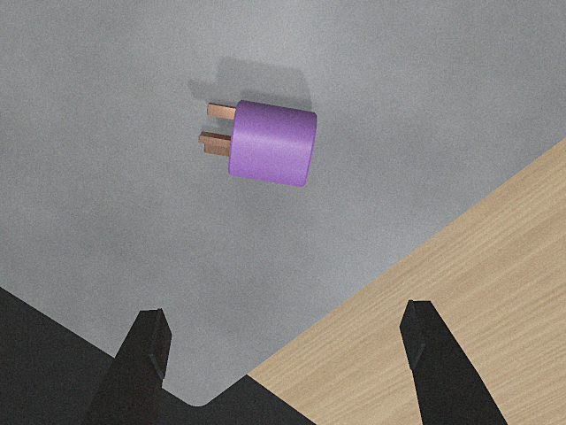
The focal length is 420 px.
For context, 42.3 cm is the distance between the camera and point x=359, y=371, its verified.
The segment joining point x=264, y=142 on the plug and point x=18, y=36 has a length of 18.6 cm.
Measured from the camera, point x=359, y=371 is 42.3 cm away.
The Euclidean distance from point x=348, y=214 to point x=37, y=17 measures 26.3 cm.
